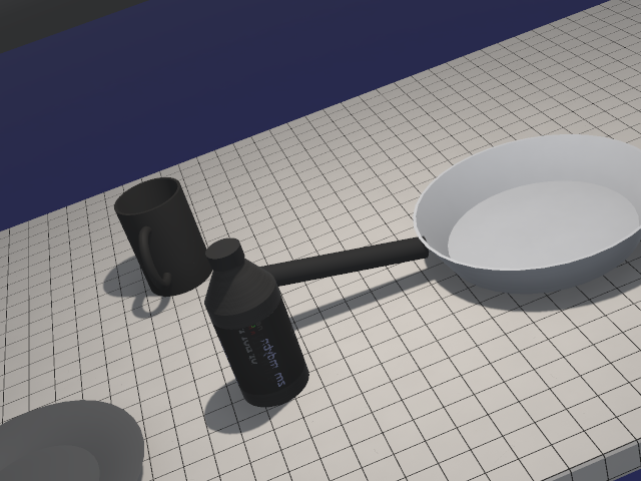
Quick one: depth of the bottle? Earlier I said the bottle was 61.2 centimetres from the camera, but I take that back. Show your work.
True span ~ 6.1 cm
Edge pixels: (217, 335), (284, 308)
Span in the image = sqrt((284 - 217)**2 + (335 - 308)**2) = 72 px
Focal length ~ 940 px
Depth = focal length * true span / span in the image = 940 * 6.1 / 72 = 79.6 cm
